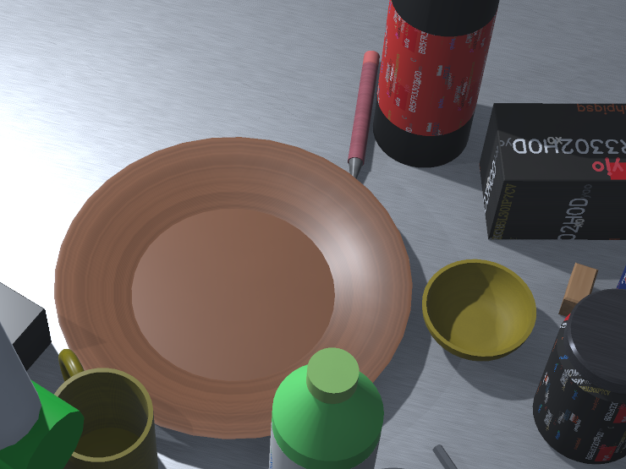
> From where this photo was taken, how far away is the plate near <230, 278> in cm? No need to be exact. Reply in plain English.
The camera is separated from the plate near <230, 278> by 106 cm.
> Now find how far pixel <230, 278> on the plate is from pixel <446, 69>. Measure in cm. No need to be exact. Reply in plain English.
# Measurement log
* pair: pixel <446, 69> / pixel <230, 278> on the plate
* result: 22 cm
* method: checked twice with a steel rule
Pixel <230, 278> on the plate and pixel <446, 69> are 22 cm apart.
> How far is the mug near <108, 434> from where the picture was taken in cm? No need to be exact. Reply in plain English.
The depth of the mug near <108, 434> is 100 cm.
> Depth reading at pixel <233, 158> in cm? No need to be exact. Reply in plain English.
The depth of pixel <233, 158> is 113 cm.
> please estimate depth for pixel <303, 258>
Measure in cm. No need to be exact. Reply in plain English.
The scene depth at pixel <303, 258> is 109 cm.
